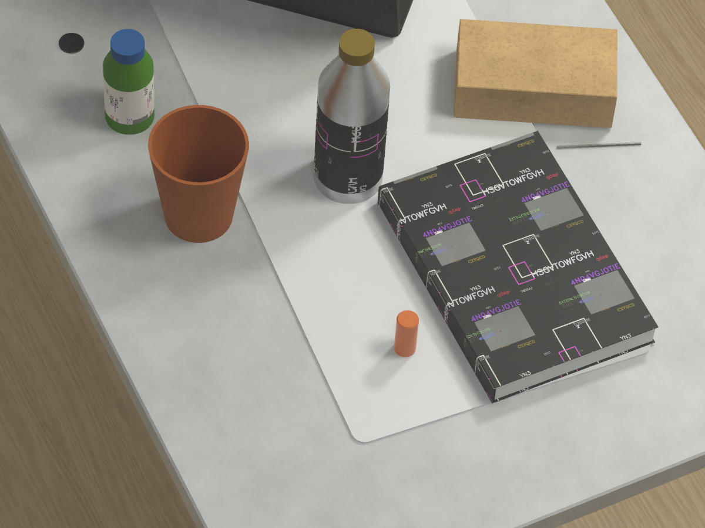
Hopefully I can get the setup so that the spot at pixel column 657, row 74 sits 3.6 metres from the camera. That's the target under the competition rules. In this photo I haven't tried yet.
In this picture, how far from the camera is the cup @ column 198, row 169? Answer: 2.71 metres
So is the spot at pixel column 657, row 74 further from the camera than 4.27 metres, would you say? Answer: no
